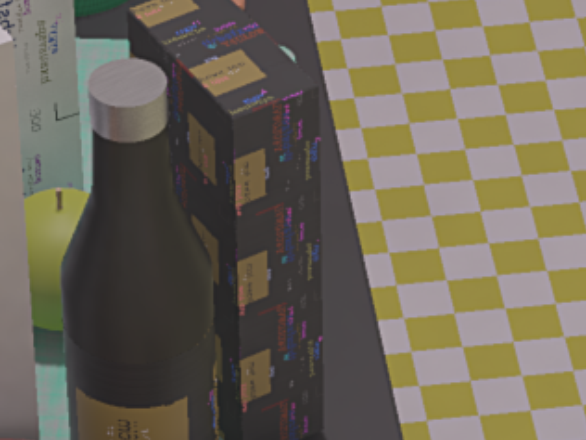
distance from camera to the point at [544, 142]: 3.3 m
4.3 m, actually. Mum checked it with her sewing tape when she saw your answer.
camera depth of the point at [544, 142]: 4.3 m
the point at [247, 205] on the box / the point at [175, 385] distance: 0.1 m
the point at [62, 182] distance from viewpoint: 2.8 m
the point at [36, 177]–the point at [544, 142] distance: 1.6 m
